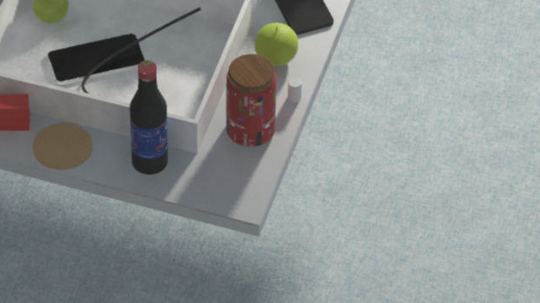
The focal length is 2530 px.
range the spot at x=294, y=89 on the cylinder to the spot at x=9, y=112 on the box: 1.6 feet.
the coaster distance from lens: 13.7 feet.
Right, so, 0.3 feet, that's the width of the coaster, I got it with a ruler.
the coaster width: 0.3 feet.
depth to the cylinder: 13.1 feet.
